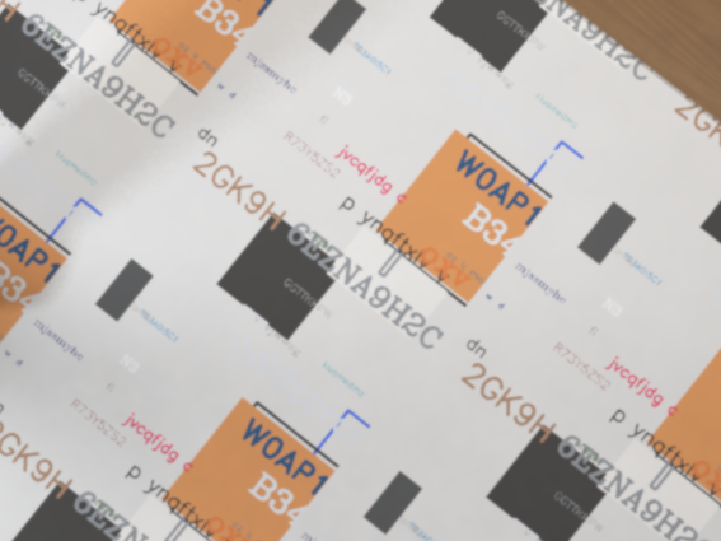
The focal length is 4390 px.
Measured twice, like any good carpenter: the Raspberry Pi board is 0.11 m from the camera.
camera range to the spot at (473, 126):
2.33 m
